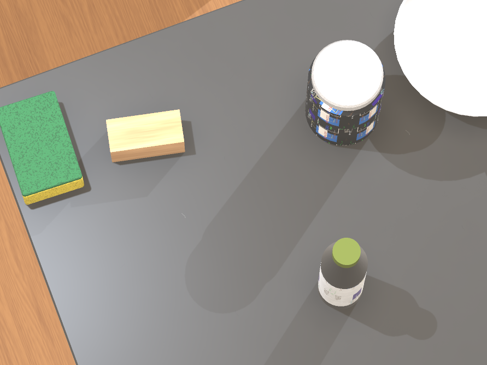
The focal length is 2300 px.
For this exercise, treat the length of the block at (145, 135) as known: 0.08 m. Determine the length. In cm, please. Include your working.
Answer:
Actual size ≈ 8.0 cm (your figure)
No estimate is needed, so the answer is 8.0 cm.
